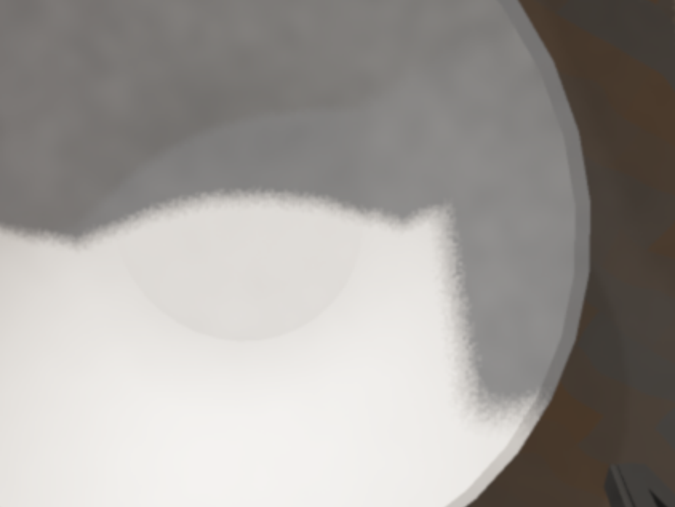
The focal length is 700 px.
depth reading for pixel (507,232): 16.3 cm
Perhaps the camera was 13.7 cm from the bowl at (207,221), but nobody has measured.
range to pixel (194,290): 19.7 cm
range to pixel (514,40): 13.6 cm
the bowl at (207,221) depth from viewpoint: 19.2 cm
